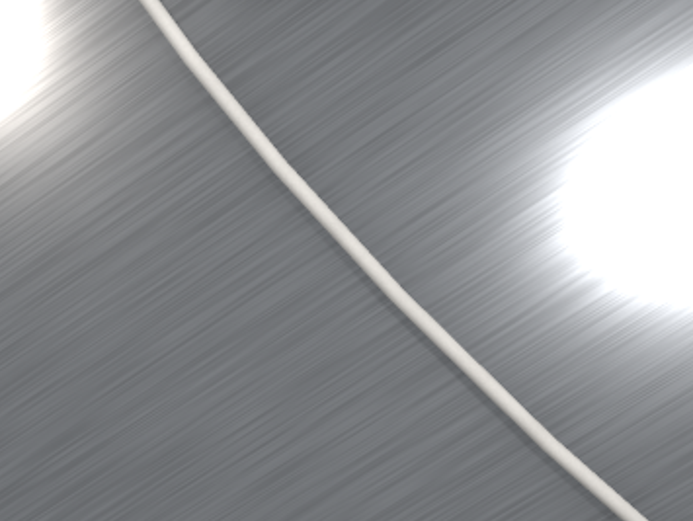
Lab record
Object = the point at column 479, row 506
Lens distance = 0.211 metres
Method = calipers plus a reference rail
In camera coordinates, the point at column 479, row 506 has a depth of 0.211 metres.
